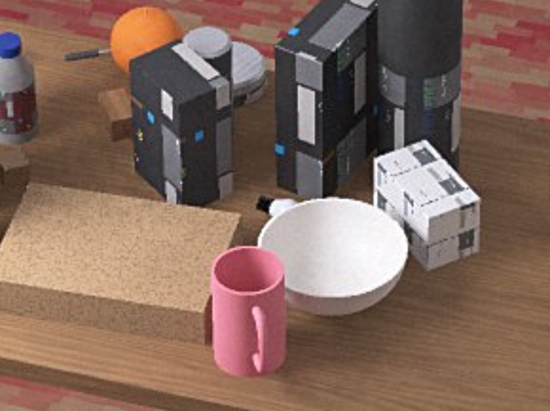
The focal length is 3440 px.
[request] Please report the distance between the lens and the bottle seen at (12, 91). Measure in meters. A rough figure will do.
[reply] 3.7 m.
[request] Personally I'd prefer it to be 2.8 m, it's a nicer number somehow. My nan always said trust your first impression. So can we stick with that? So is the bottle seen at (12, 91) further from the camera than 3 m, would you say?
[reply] Yes.
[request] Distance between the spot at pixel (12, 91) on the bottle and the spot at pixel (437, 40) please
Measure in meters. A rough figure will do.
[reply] 0.5 m.
